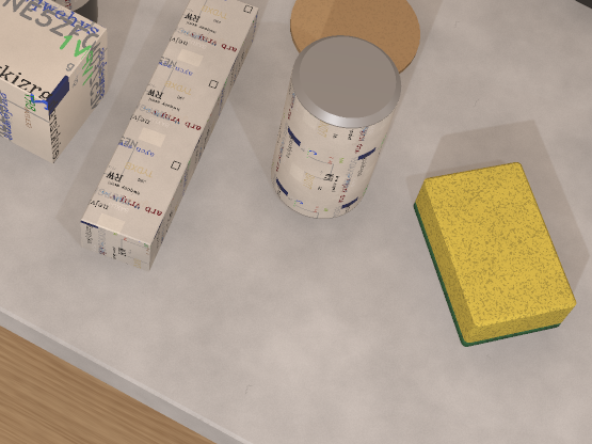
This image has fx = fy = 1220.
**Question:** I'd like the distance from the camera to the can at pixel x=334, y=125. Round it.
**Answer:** roughly 71 cm

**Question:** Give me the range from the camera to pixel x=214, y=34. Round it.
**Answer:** roughly 83 cm

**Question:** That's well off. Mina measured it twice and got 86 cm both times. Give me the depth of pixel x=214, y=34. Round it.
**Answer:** 86 cm

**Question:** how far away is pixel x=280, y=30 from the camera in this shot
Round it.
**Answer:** roughly 92 cm

